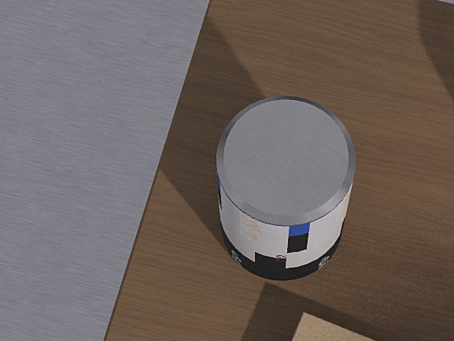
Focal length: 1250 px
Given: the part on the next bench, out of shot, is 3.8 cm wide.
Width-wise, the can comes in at 7 cm.
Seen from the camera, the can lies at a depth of 65 cm.
